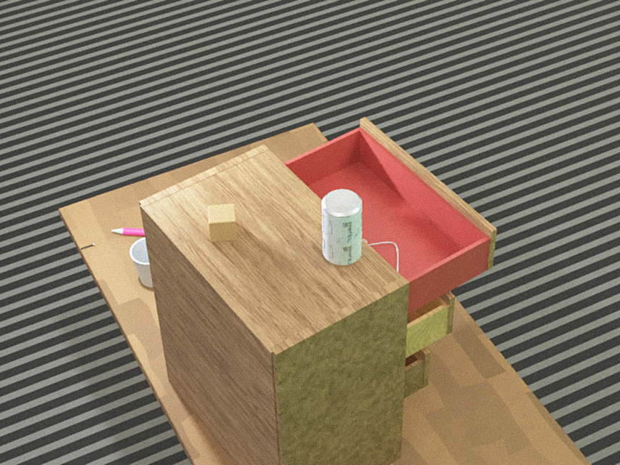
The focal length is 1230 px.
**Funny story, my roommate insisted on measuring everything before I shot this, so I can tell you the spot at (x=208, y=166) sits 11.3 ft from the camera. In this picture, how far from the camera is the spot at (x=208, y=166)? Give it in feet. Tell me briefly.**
The depth is 11.3 ft.

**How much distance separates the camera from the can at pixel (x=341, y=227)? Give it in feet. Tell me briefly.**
The depth is 7.5 ft.

